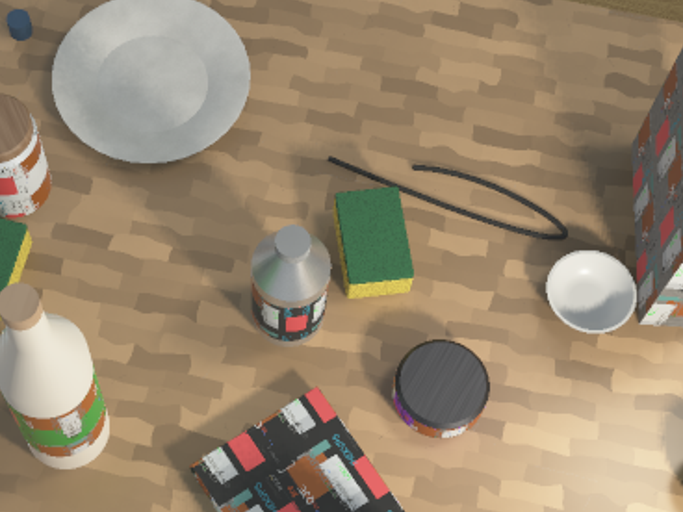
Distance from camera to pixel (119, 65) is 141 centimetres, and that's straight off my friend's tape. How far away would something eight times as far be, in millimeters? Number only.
11280
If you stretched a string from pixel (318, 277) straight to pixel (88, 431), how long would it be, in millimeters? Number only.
235
